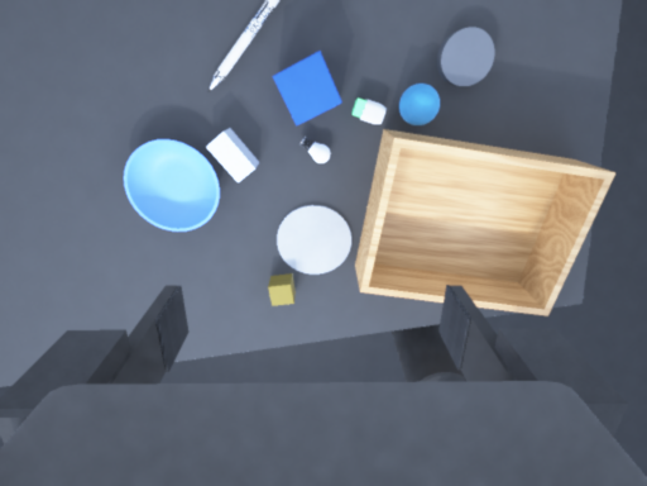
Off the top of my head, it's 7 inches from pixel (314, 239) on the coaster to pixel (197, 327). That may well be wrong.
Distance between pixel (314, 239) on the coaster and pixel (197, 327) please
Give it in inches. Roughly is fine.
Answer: 8 inches
